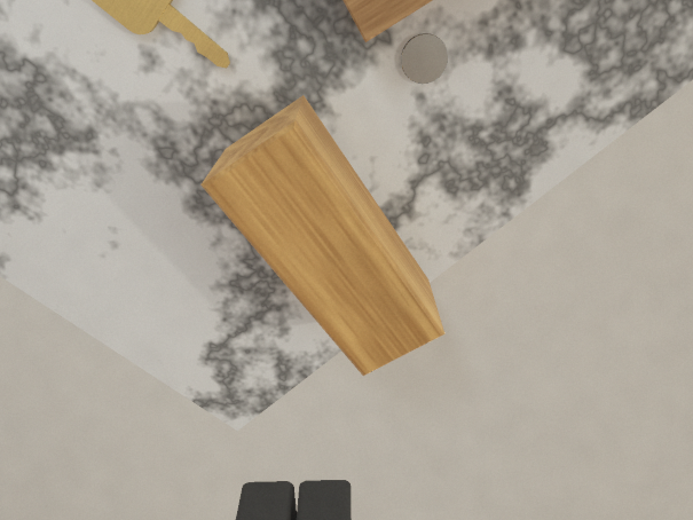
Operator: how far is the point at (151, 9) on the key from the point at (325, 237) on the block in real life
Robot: 0.106m
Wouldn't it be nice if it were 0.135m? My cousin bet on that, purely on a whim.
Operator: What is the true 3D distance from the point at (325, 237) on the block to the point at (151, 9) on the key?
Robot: 0.106m
